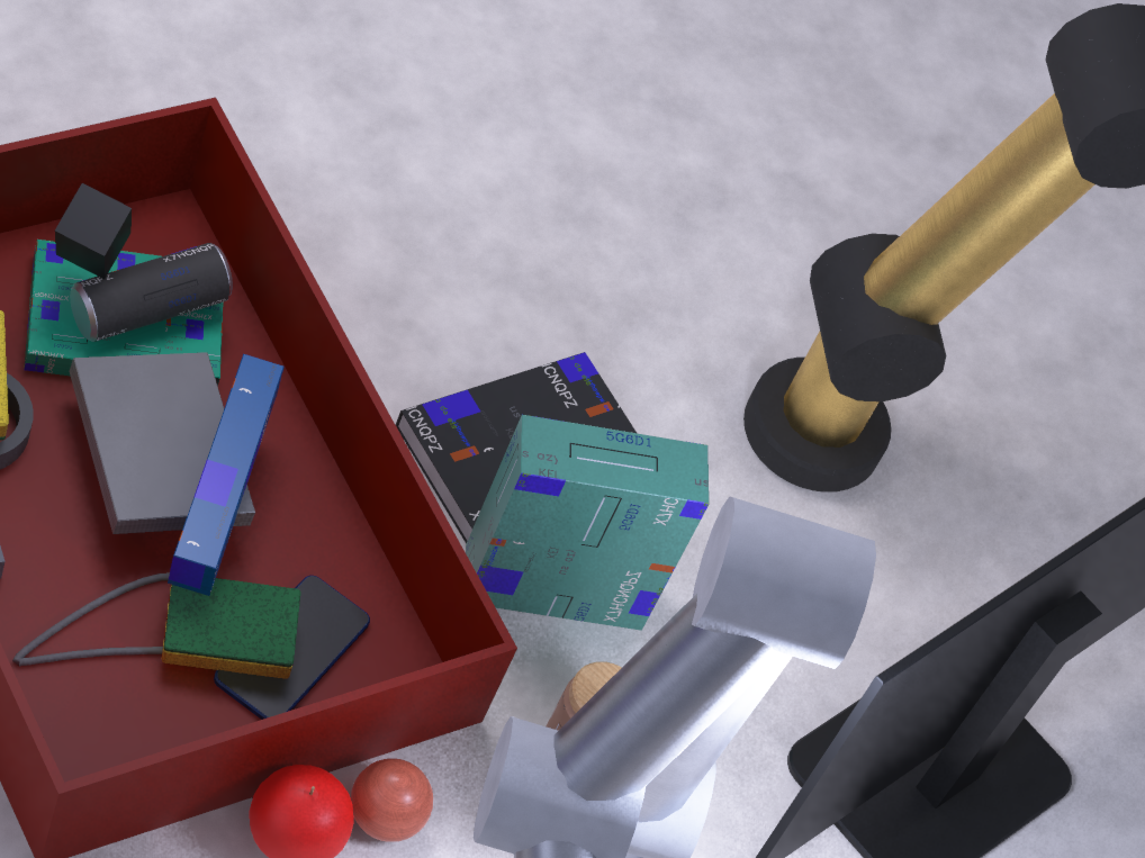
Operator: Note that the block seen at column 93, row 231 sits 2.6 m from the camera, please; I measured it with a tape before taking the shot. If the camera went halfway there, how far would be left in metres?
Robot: 1.3 m
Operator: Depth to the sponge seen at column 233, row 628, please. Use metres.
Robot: approximately 2.53 m
